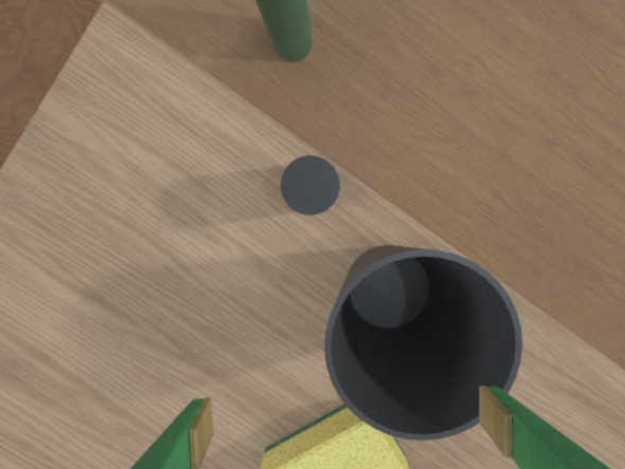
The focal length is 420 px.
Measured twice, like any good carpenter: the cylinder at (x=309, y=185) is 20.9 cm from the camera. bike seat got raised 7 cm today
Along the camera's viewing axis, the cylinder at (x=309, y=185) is 20.9 cm out.
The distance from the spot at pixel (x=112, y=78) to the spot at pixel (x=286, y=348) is 19.7 cm.
